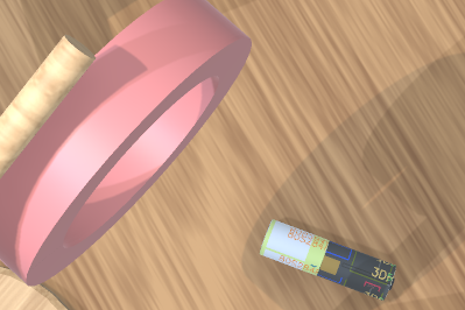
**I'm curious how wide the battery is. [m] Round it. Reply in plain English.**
It measures about 0.02m.

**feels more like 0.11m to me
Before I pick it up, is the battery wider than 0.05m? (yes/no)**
No.

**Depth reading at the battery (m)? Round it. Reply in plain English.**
About 0.63m.

